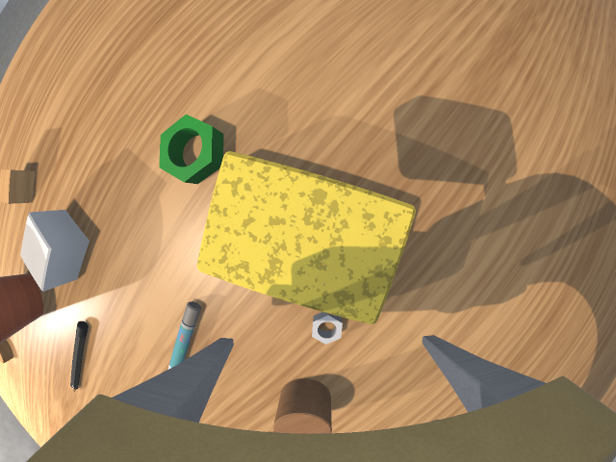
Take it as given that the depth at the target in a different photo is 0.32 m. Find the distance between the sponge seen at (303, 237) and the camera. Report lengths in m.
0.116
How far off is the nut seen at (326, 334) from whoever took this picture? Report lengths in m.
0.143
